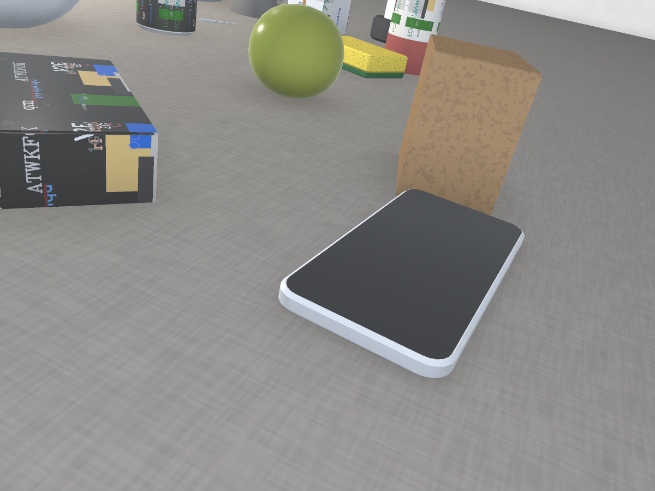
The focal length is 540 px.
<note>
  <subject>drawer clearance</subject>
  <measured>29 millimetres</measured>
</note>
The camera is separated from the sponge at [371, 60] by 600 millimetres.
